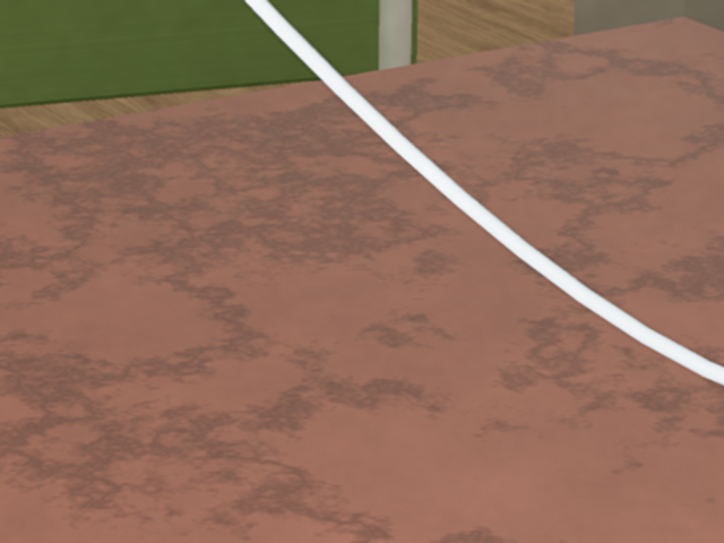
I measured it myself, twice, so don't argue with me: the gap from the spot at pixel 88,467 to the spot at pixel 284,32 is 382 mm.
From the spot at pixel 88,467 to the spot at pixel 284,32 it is 382 mm.
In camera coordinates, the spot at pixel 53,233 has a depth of 1139 mm.
